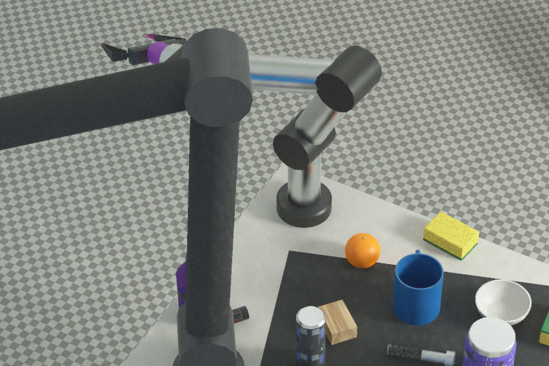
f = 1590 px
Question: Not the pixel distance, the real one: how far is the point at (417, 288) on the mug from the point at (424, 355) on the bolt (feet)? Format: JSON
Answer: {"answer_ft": 0.4}

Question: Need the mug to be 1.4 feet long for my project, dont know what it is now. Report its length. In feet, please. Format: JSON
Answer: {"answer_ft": 0.4}

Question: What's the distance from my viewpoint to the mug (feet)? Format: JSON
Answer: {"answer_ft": 9.5}

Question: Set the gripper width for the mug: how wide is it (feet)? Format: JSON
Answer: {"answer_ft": 0.3}

